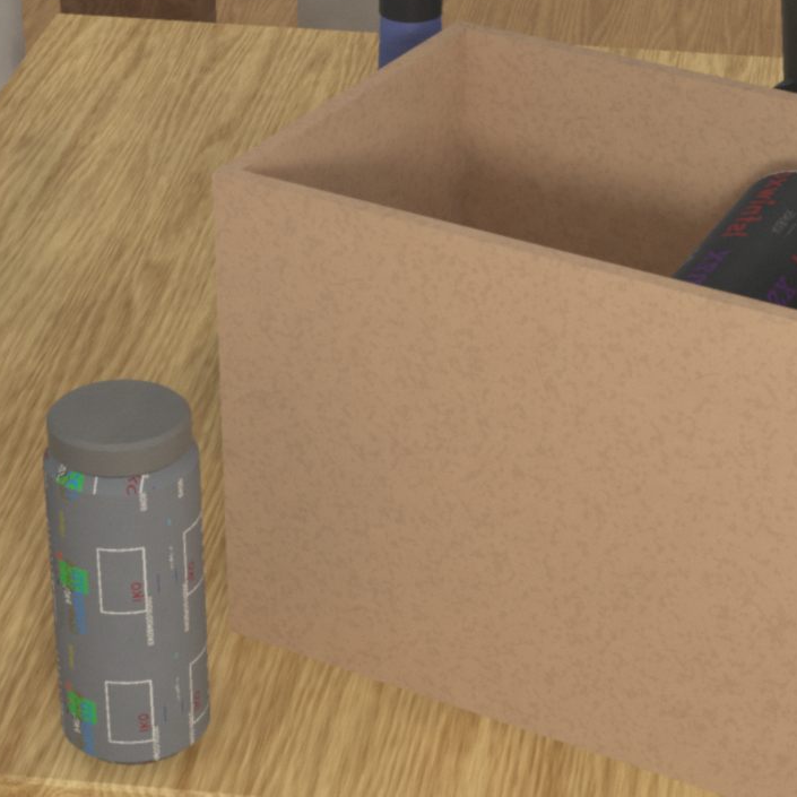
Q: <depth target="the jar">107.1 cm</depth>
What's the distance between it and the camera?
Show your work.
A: Depth ≈ 107.1 cm (from the question)
Answer: 107.1 cm
